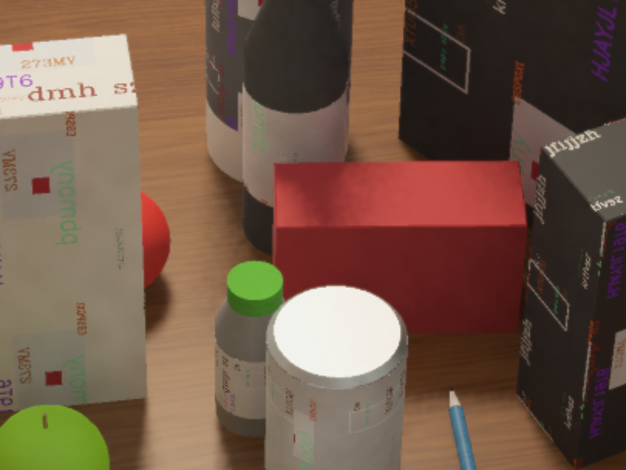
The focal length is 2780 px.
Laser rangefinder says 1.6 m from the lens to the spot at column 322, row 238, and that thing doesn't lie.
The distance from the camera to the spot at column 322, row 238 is 1.6 m.
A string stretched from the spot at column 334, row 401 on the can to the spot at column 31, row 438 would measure 0.17 m.
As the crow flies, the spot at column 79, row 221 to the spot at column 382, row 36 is 0.41 m.
